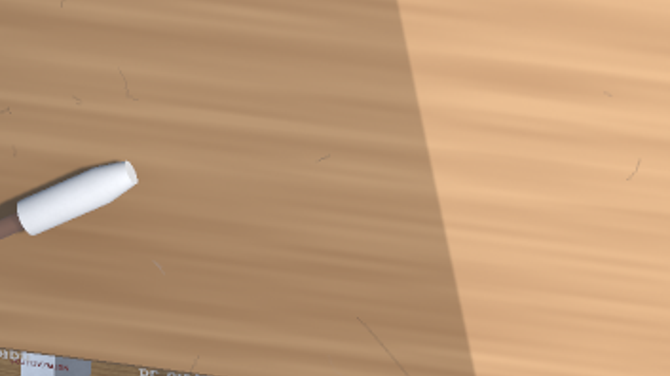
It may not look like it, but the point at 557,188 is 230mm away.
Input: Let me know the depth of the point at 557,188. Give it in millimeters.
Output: 230mm
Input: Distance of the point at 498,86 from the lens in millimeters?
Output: 220mm
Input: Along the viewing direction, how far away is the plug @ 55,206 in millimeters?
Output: 220mm
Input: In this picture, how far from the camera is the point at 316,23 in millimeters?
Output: 213mm
